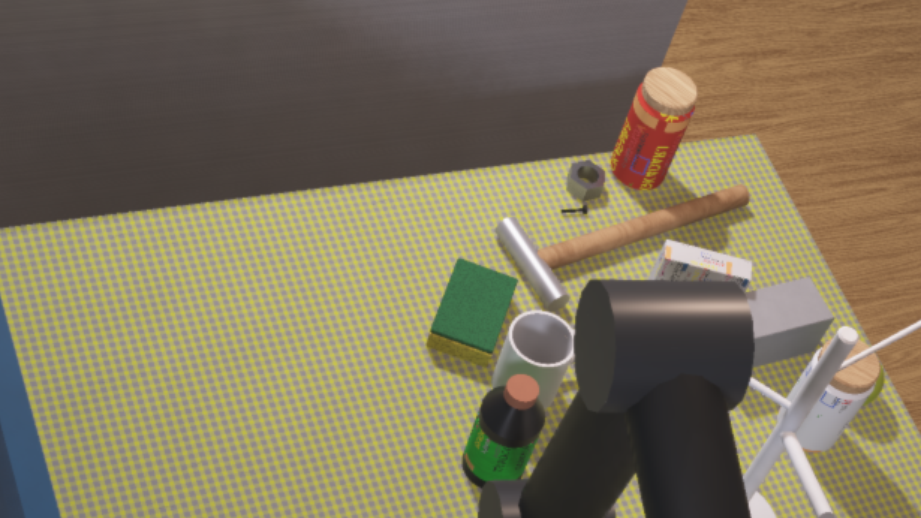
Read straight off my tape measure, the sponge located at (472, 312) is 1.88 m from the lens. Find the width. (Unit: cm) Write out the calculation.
Depth: about 188.0 cm (from the question)
Edges: (440, 301), (502, 323)
Apparent size = sqrt((502 - 440)^2 + (323 - 301)^2) = 66 px
Focal length: about 1580 px
Physical size = depth * apparent size / focal length = 188.0 * 66 / 1580 = 7.9 cm
